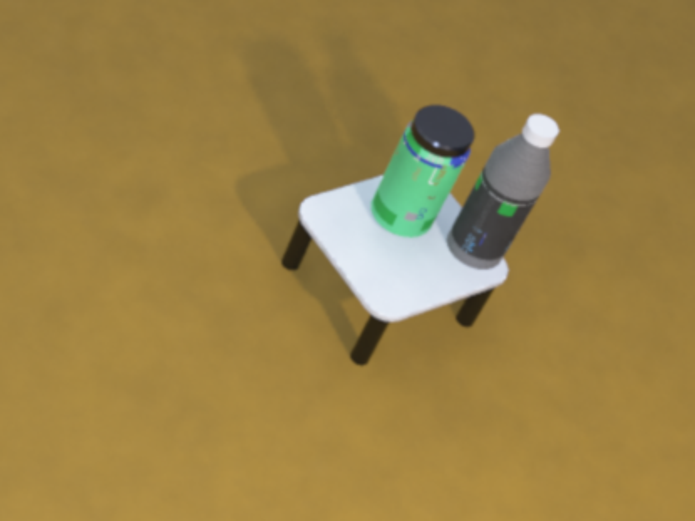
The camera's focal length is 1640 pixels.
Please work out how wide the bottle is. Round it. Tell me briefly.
Just about 6 centimetres.
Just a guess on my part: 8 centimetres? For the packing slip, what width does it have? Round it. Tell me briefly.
Something like 6 centimetres.
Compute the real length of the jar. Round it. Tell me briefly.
14 centimetres.
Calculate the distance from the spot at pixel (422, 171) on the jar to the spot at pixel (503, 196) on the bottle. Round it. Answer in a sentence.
The distance is about 8 centimetres.
